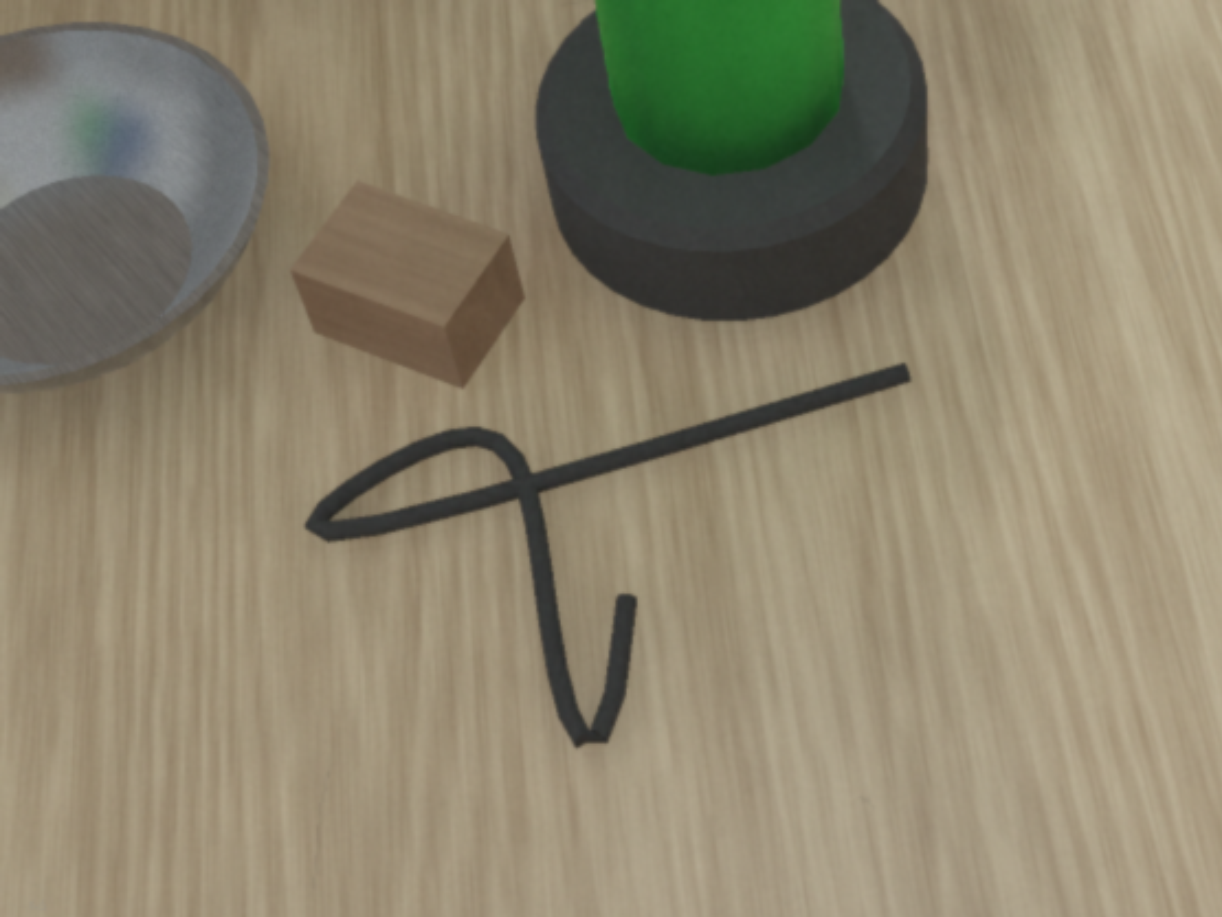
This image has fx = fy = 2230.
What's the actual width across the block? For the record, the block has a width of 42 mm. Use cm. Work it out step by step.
Real size ≈ 4.2 cm (given)
No estimate is needed, so the answer is 4.2 cm.
